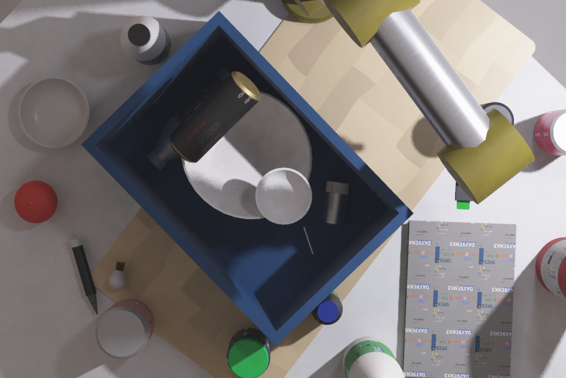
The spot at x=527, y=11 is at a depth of 9 ft.
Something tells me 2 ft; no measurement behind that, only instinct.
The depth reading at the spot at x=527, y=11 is 9 ft.
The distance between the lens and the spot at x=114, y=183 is 6 ft.
